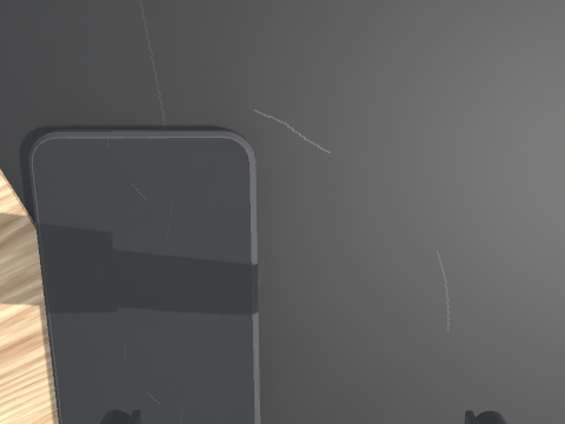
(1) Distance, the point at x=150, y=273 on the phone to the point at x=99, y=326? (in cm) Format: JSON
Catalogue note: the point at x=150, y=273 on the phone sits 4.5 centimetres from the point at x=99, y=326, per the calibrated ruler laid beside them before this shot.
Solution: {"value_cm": 4.5}
